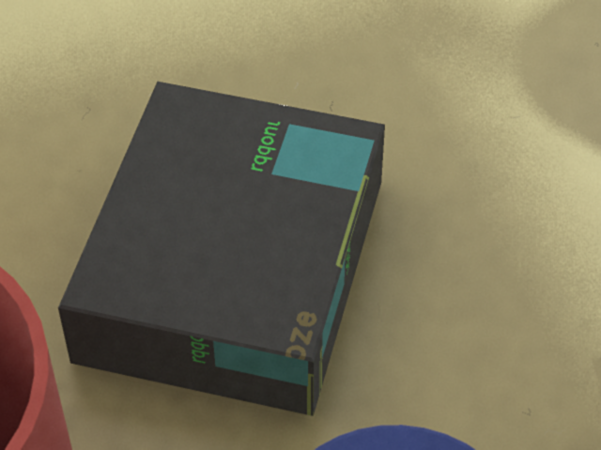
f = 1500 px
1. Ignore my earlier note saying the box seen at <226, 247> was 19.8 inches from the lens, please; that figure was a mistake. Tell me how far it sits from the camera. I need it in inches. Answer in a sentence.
It's roughly 17.4 inches from the lens.
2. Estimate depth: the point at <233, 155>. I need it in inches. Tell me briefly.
About 18.3 inches from the camera.
